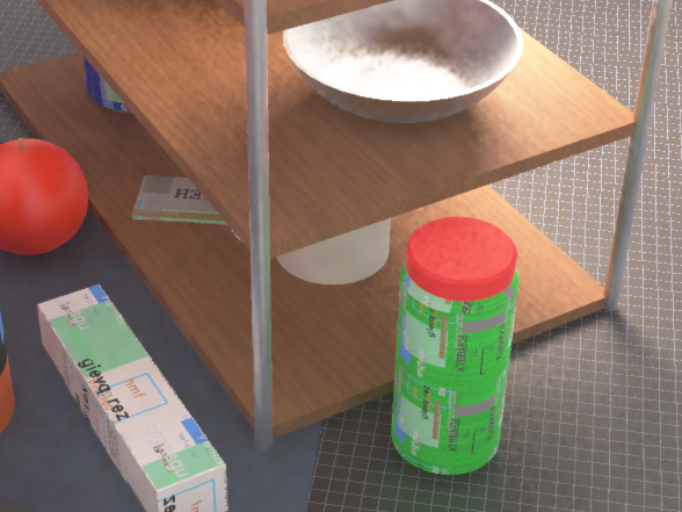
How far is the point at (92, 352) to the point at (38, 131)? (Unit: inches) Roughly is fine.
~12 in.
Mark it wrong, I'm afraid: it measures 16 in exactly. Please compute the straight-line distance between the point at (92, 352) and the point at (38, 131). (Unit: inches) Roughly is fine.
16 in.
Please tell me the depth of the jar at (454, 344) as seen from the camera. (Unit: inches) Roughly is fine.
~43 in.
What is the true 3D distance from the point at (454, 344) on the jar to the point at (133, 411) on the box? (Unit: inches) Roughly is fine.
~10 in.
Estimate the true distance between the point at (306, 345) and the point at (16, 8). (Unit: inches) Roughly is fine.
~28 in.
